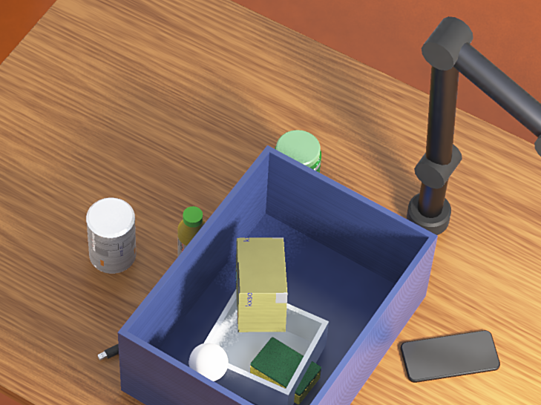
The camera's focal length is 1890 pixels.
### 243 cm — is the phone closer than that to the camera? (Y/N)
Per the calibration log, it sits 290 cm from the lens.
N

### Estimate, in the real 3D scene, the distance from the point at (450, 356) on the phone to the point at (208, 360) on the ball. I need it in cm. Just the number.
39

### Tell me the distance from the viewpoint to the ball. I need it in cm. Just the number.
276

